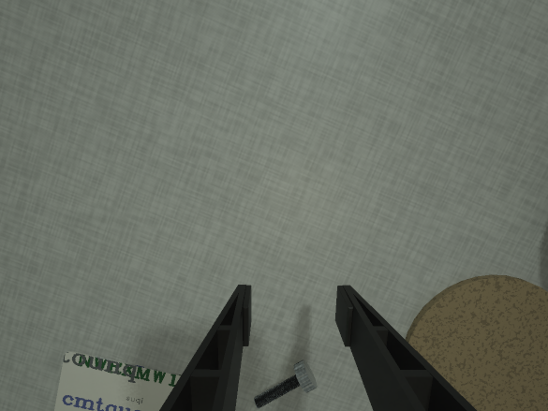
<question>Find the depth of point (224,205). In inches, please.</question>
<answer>5.8</answer>
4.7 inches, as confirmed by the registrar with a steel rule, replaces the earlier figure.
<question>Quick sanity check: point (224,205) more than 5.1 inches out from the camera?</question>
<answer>No</answer>
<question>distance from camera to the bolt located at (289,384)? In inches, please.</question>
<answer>4.8</answer>
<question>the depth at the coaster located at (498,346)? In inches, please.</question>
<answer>5</answer>
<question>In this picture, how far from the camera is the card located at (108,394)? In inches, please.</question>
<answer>5</answer>
